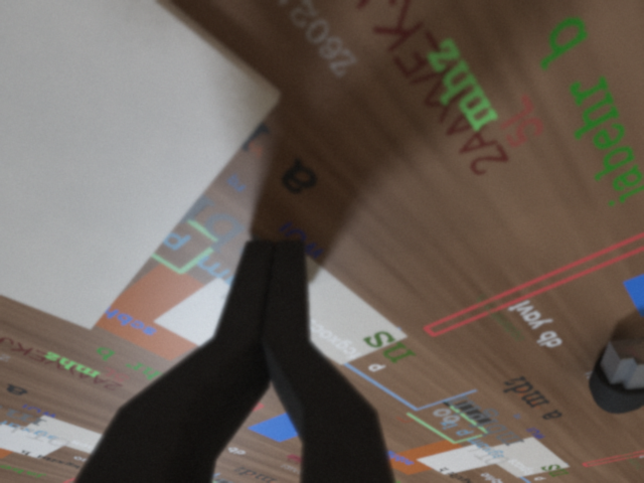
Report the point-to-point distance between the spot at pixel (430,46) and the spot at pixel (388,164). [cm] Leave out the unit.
2.4
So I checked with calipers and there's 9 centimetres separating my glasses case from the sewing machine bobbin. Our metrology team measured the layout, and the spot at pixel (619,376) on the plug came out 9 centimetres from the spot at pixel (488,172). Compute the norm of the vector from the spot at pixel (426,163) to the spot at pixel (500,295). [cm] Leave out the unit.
5.3
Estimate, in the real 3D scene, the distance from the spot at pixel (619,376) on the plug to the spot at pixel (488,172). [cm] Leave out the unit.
9
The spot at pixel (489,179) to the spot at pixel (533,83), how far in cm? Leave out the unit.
2.2
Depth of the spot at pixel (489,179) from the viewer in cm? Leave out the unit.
8.9
